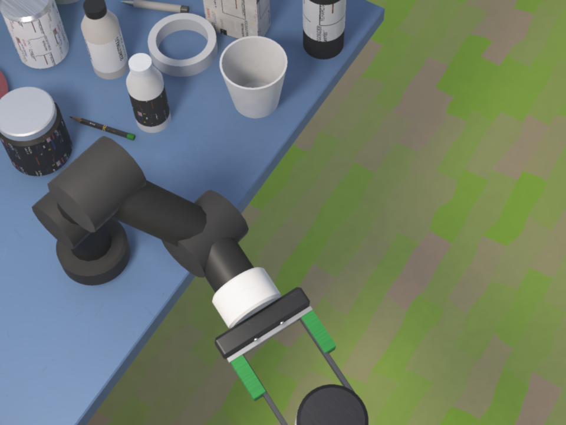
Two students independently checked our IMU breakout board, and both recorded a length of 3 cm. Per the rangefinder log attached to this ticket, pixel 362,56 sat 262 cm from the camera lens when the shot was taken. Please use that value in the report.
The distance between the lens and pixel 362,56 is 262 cm.
